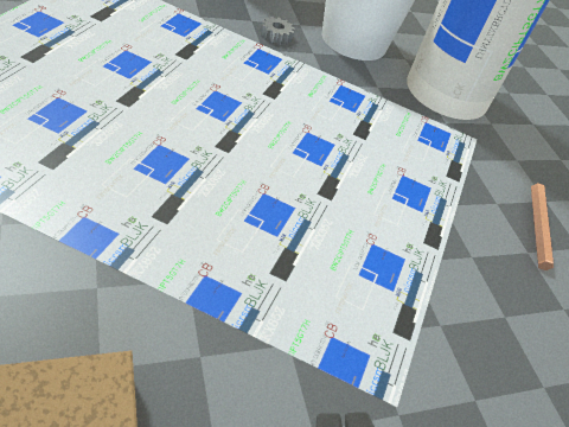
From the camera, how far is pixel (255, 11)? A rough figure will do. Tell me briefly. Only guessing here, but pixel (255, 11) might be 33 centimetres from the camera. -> About 43 centimetres.
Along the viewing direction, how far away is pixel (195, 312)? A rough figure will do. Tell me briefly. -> It's 24 centimetres away.
